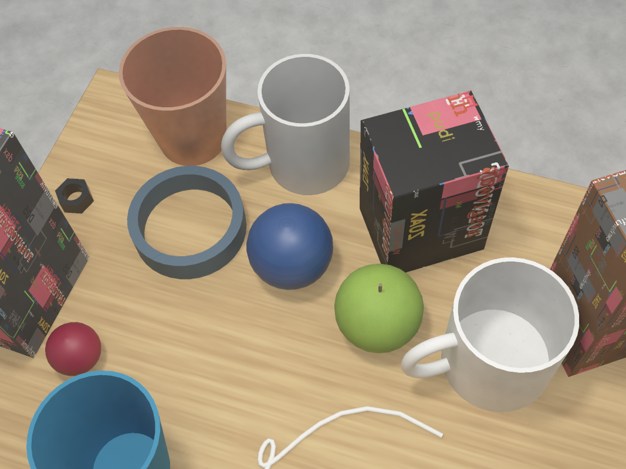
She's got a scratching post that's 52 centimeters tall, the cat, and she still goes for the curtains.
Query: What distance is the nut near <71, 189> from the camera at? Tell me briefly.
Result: Roughly 70.4 centimeters.
